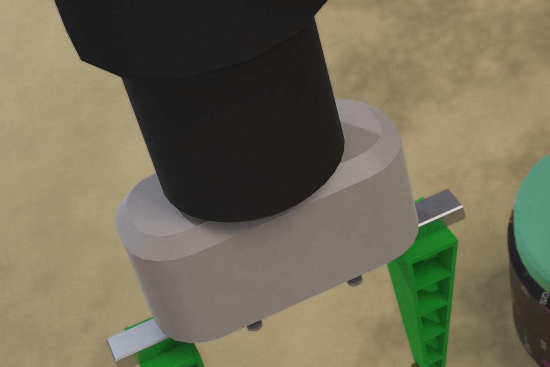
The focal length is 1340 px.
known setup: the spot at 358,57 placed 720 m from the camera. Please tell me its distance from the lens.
I think there's been a mix-up: it looks like 720 mm, not 720 m.
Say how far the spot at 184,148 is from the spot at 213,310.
Approx. 58 mm.
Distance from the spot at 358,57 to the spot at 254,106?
Approx. 377 mm.
